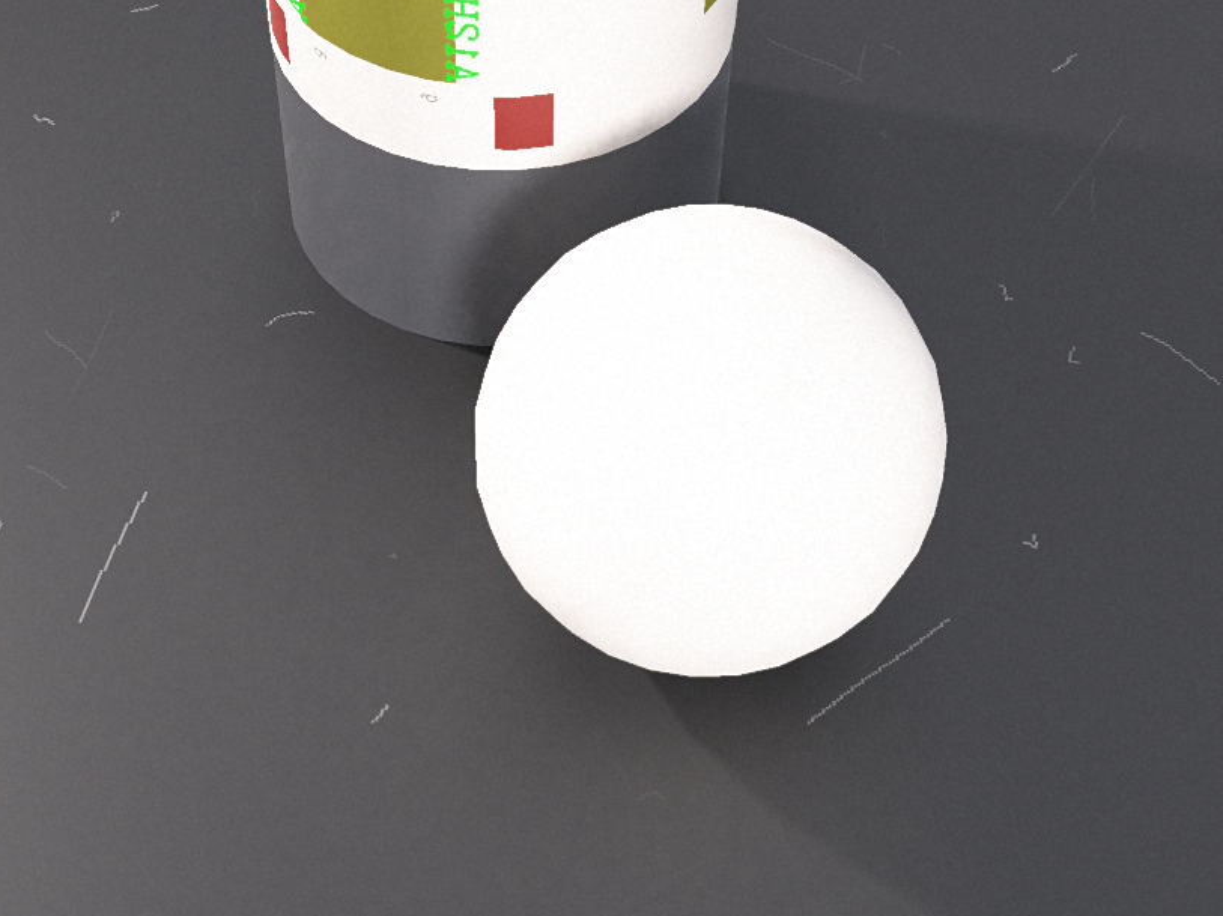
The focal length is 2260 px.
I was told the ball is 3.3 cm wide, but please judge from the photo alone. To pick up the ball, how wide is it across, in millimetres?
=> The ball has a width of 64 millimetres.
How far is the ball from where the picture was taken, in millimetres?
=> The z-distance from the camera to the ball is 289 millimetres.
